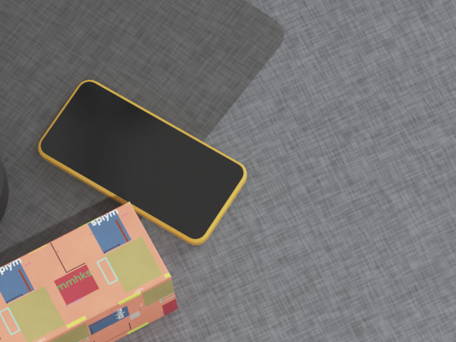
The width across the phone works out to 0.07 meters.
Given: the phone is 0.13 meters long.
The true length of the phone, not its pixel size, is 0.13 meters.
